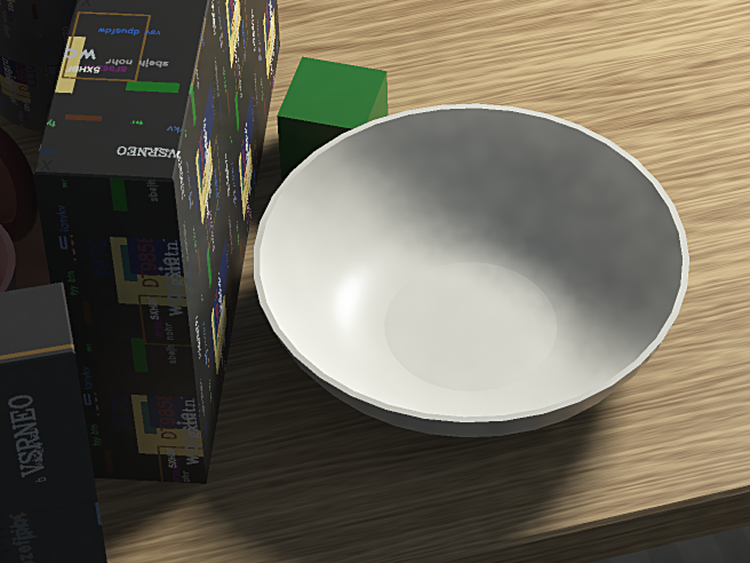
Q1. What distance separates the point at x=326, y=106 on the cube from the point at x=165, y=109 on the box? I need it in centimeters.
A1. 22.2

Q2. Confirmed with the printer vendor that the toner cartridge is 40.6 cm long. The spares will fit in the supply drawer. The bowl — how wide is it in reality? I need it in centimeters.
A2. 19.4

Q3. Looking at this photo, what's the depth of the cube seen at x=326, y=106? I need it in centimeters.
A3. 127.9

